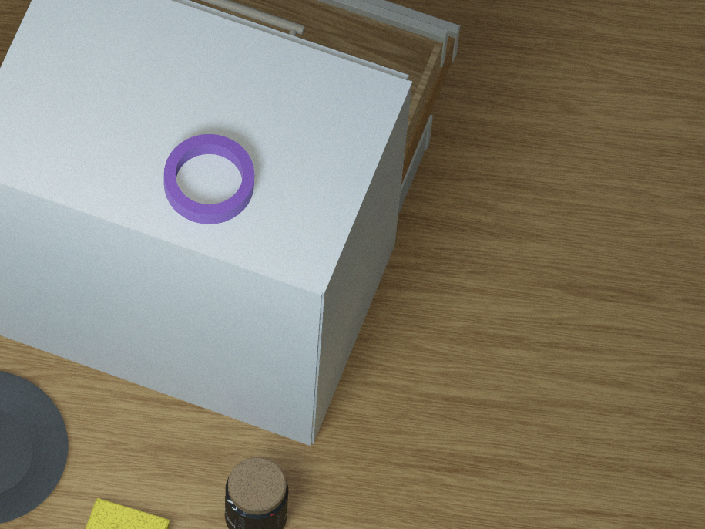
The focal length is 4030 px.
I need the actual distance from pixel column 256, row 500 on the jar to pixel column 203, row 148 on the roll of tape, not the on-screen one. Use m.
0.45 m

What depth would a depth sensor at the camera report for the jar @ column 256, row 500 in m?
4.74 m

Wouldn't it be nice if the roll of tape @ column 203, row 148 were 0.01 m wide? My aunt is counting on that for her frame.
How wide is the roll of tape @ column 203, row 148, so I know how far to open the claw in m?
0.1 m

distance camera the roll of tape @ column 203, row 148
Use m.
4.56 m

